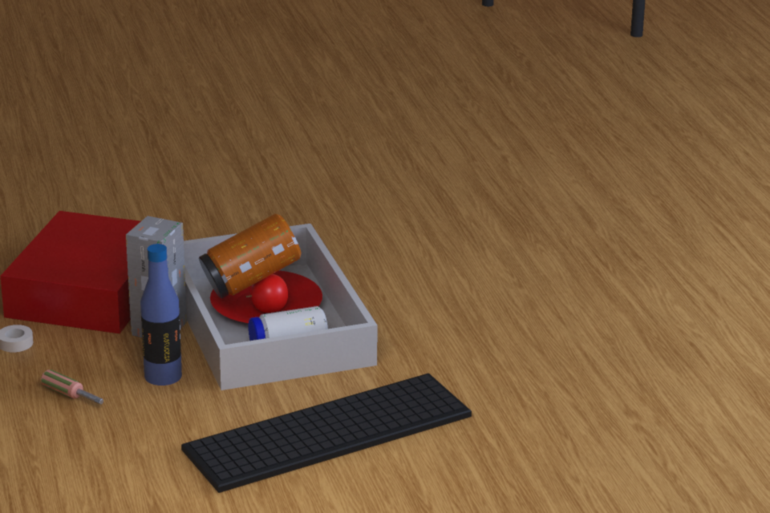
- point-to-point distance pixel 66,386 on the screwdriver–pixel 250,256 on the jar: 0.38 metres
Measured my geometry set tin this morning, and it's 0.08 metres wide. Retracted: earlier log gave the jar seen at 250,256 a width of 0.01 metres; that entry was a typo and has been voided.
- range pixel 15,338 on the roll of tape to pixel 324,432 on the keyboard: 0.58 metres
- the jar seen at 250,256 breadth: 0.09 metres
